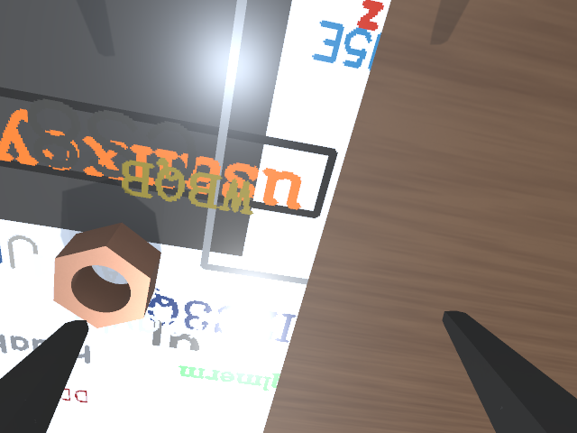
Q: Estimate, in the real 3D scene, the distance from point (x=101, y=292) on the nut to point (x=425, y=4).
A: roughly 17.6 cm
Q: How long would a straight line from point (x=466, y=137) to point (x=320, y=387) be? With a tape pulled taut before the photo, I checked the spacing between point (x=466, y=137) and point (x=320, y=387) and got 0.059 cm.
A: I think there's been a mix-up: it looks like 15.4 cm, not 0.059 cm.
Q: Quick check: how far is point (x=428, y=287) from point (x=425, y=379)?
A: roughly 6.6 cm
